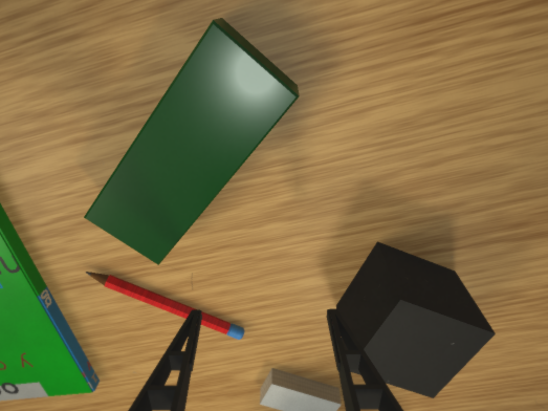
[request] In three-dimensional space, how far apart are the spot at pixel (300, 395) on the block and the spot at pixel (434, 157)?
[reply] Roughly 154 millimetres.
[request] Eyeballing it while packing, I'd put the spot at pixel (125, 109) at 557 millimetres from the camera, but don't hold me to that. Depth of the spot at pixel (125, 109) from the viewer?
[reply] I'd say 171 millimetres.
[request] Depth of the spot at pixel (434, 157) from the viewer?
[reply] Somewhere near 179 millimetres.
